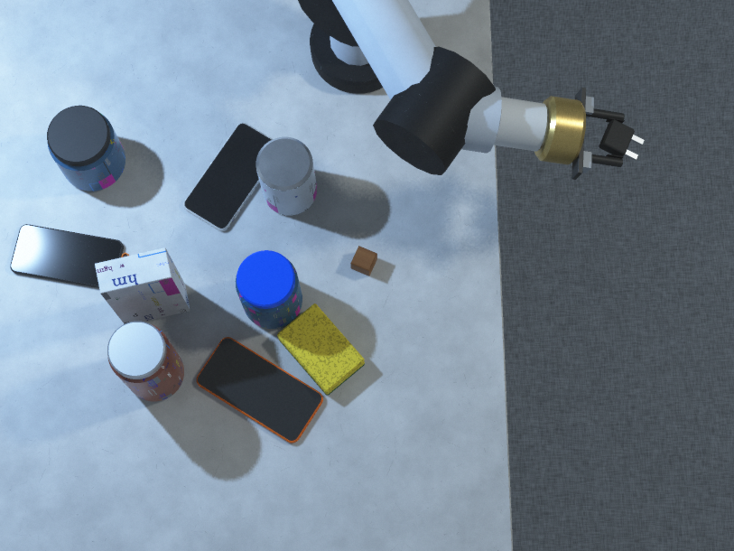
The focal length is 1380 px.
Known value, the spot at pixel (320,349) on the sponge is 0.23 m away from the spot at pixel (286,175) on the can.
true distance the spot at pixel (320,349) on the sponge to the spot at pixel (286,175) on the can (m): 0.23
